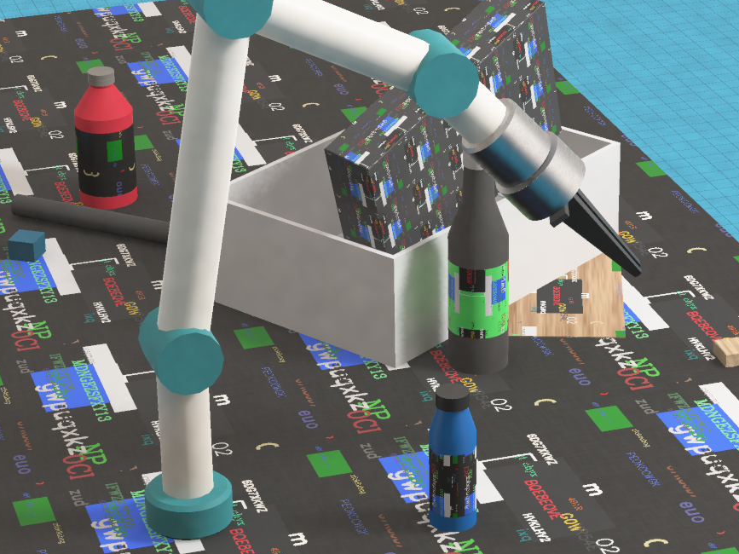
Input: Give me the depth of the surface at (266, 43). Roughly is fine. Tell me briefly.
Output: Around 350 centimetres.
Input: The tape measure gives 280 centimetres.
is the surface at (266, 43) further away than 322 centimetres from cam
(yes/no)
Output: no
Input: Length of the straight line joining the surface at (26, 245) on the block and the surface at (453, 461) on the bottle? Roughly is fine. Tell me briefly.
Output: Straight line: 59 centimetres.
